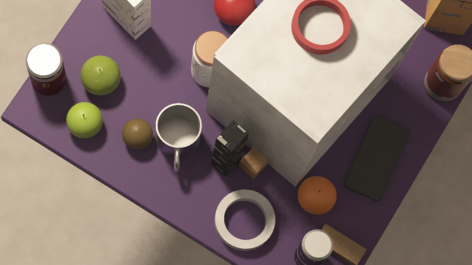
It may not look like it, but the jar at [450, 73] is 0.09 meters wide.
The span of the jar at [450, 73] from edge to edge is 0.09 meters.
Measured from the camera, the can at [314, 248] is 2.94 meters away.
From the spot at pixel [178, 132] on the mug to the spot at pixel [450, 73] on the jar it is 0.66 meters.
